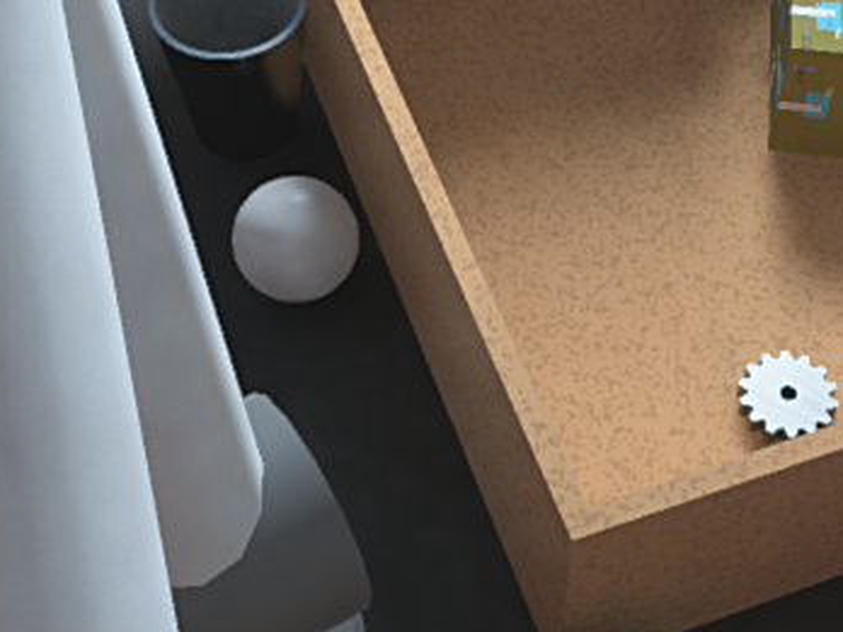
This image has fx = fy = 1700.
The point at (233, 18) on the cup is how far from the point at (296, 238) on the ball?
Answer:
14.3 centimetres
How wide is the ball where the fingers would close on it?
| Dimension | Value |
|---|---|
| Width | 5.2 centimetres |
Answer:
5.2 centimetres
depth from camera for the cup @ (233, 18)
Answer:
79.4 centimetres
